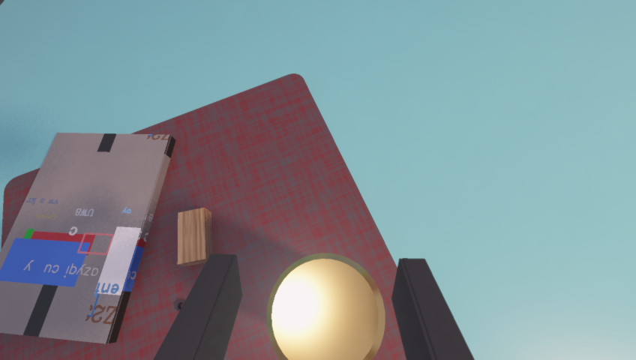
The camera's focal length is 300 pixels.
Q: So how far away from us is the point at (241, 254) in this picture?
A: 11.8 inches
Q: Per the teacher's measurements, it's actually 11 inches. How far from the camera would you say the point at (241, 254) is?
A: 11 inches
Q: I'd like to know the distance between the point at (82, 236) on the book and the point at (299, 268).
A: 10 inches
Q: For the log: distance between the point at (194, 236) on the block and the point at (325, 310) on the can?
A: 6.8 inches
